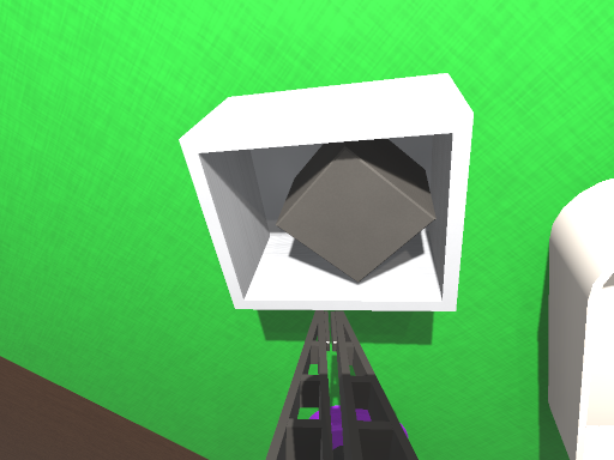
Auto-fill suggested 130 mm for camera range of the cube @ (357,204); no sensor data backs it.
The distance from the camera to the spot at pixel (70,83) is 201 mm.
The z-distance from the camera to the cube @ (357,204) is 157 mm.
